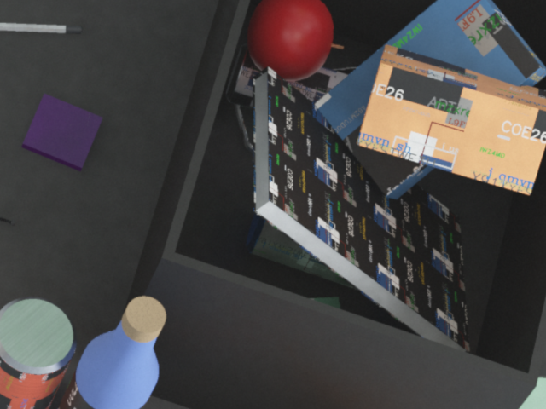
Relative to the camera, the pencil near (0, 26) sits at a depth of 2.68 m.
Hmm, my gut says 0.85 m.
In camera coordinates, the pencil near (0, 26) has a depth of 2.68 m.
